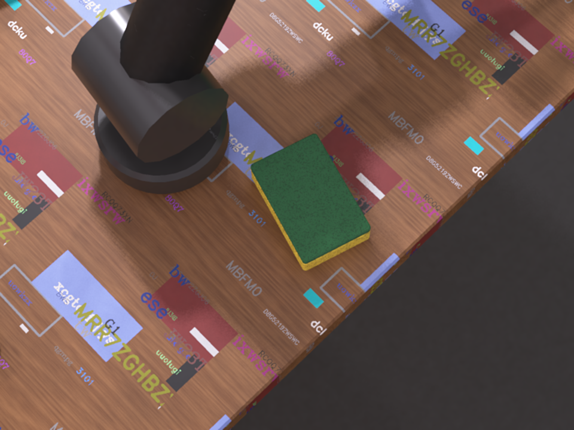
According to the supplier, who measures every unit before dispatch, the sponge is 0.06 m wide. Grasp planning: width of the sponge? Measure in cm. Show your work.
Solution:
True span = 6.0 cm (from the question)
No estimate is needed, so the answer is 6.0 cm.
